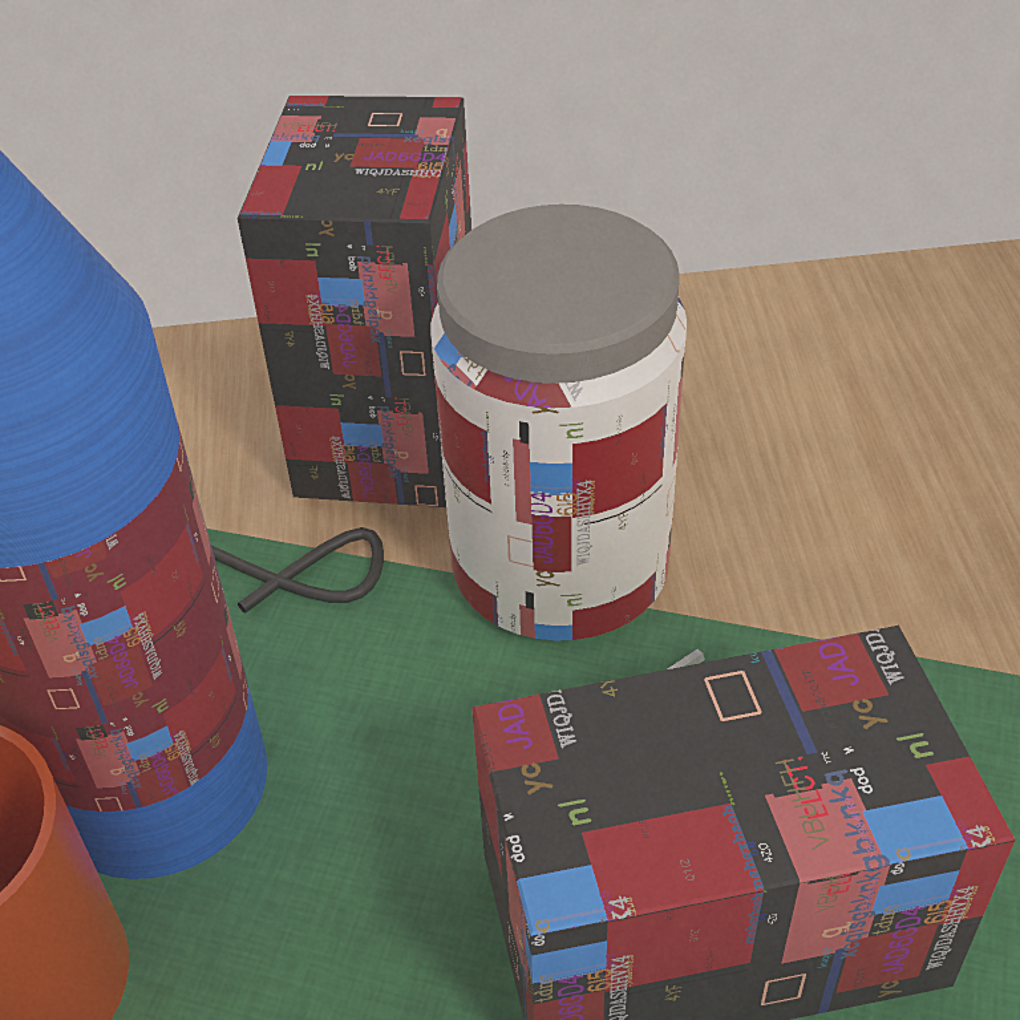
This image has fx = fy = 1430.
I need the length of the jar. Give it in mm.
147 mm.
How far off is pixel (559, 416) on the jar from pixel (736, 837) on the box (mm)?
132 mm.
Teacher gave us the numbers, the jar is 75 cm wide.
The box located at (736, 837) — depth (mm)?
355 mm.
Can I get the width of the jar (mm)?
I think there's been a mix-up: it looks like 75 mm, not 75 cm.
